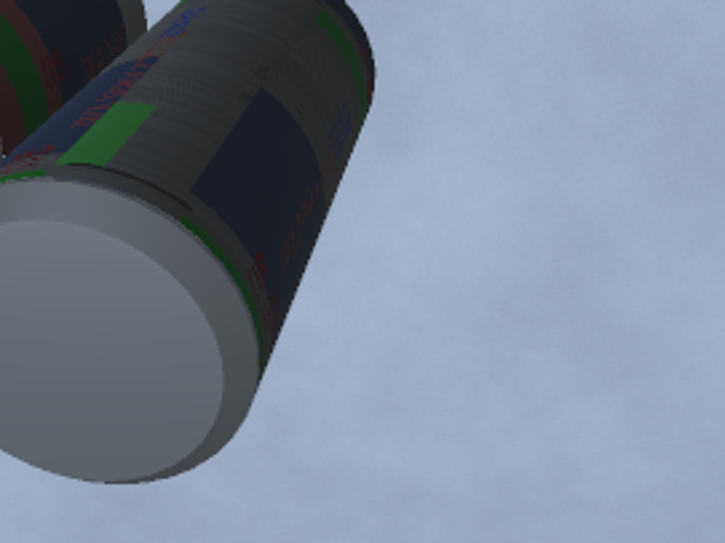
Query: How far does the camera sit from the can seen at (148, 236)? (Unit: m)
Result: approx. 0.144 m
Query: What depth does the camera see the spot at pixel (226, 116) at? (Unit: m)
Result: approx. 0.176 m
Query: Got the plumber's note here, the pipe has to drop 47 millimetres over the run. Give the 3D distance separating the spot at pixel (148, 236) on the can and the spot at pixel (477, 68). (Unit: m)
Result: approx. 0.139 m
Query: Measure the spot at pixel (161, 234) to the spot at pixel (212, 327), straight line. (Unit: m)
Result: approx. 0.015 m
